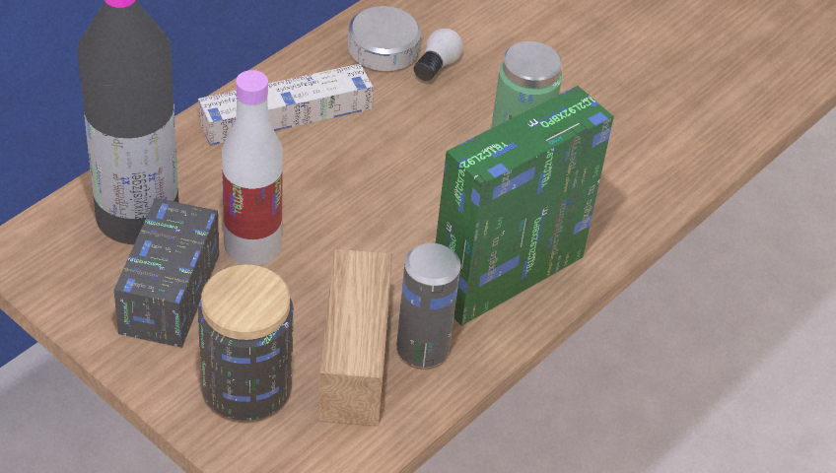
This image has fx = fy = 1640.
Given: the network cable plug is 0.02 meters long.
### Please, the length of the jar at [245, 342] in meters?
close to 0.15 meters

